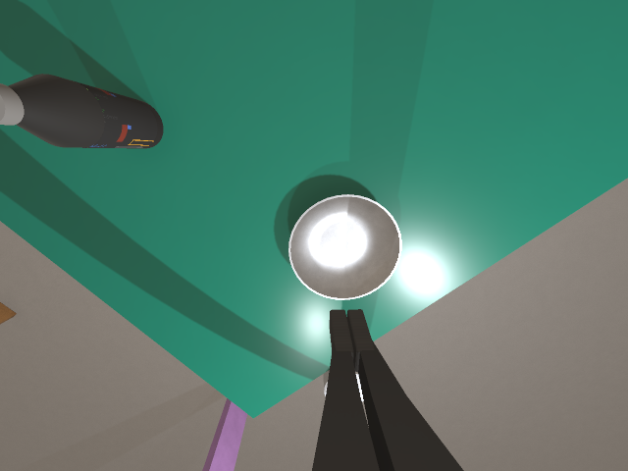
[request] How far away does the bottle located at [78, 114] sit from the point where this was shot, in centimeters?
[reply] 23.3 centimetres
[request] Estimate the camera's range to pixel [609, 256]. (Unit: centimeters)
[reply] 141.4 centimetres
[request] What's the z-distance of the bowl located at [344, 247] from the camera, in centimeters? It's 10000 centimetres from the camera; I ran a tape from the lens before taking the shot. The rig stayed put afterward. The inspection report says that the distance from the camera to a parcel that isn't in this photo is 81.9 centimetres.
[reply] Roughly 41.6 centimetres. The 10000 centimetres figure must have the wrong number or unit.
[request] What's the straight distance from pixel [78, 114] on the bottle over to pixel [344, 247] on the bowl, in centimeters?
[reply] 35 centimetres
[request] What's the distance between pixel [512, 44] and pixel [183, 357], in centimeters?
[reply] 72.6 centimetres
